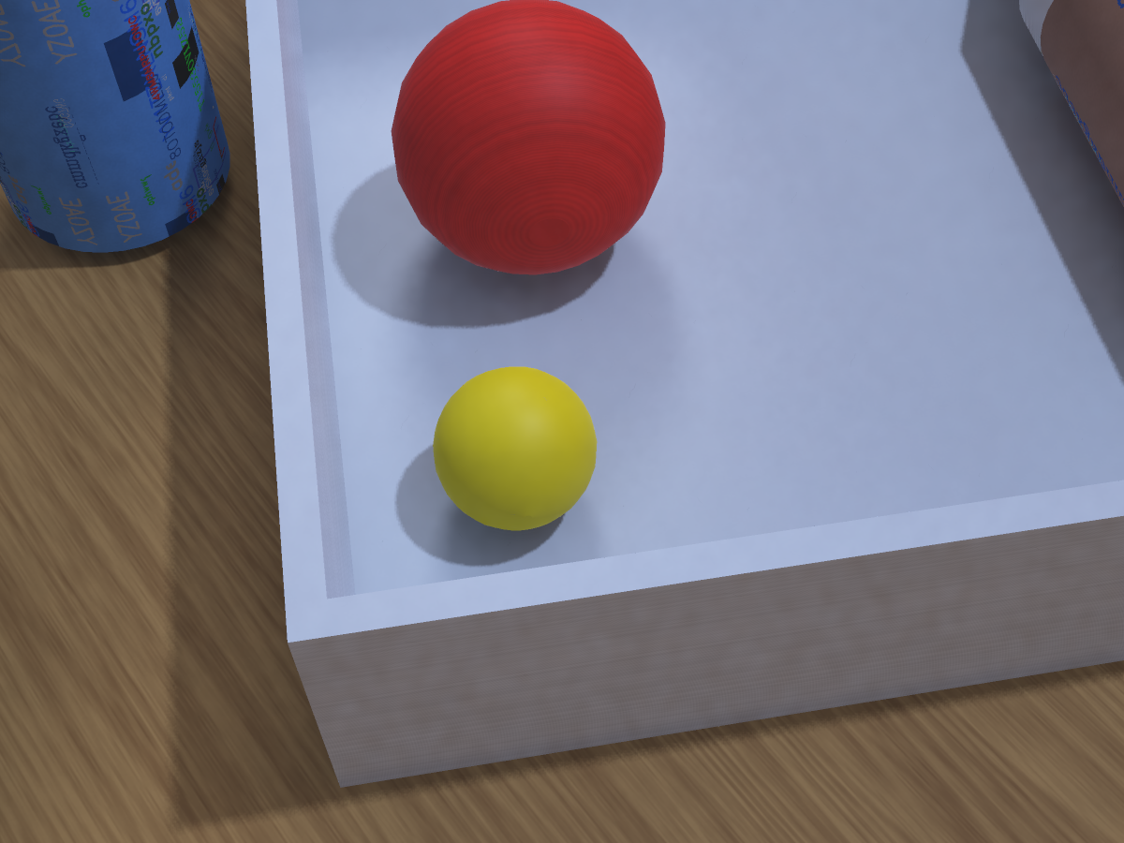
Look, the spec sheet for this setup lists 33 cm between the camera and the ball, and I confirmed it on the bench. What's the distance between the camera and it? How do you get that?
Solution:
Depth ≈ 33.0 cm, as given
There's nothing to calculate: the depth is 33.0 cm.
